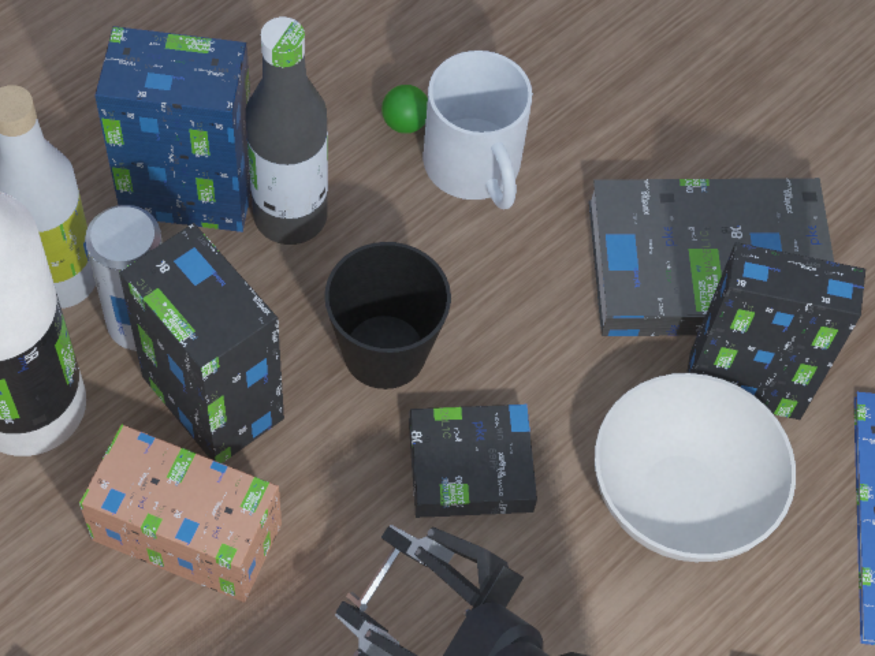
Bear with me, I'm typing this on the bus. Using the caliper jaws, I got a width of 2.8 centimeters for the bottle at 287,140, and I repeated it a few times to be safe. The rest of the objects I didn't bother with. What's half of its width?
1.4 centimeters
